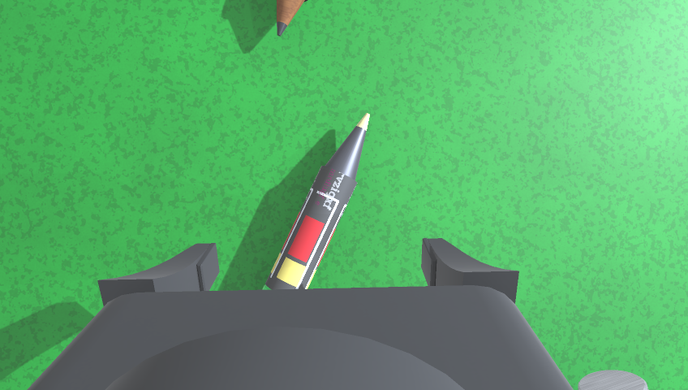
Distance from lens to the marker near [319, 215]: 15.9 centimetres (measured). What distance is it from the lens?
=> 15.9 centimetres
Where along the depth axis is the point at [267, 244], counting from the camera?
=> 17.2 centimetres
